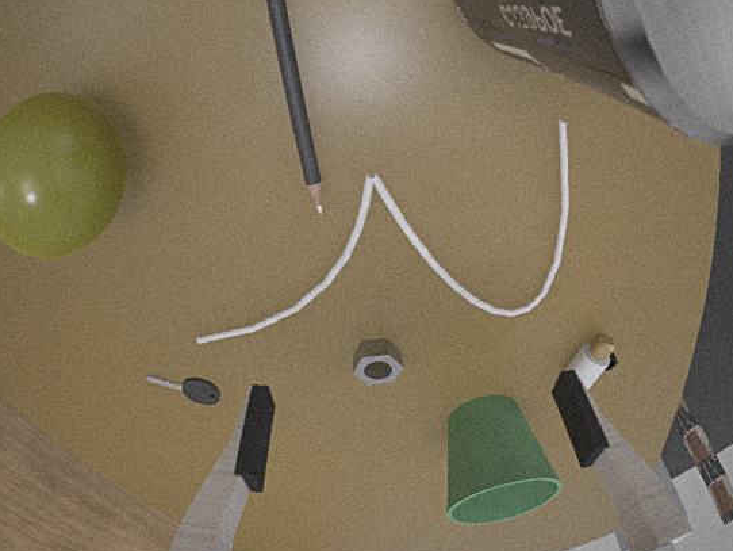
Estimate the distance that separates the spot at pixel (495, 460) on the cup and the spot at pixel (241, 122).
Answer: Roughly 232 millimeters in a straight line.
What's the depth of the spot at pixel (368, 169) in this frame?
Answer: 172 millimeters from the camera.
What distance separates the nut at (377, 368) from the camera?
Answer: I'd estimate 242 millimeters.
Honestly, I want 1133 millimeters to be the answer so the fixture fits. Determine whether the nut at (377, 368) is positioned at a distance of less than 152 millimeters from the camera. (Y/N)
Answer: N
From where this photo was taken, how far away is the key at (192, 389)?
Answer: That's 257 millimeters.
